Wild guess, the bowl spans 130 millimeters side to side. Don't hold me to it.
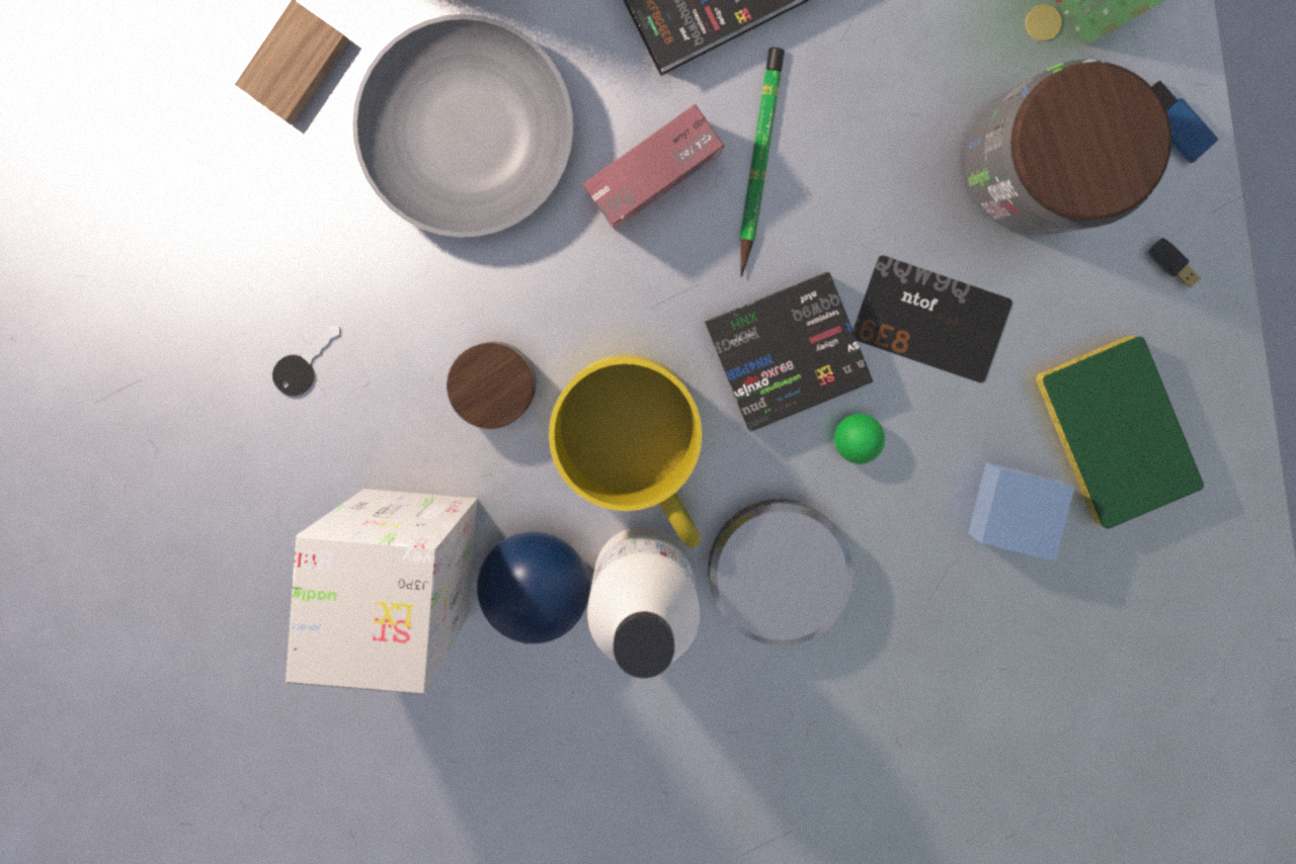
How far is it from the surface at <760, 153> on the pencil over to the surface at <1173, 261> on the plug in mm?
255
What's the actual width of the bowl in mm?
128
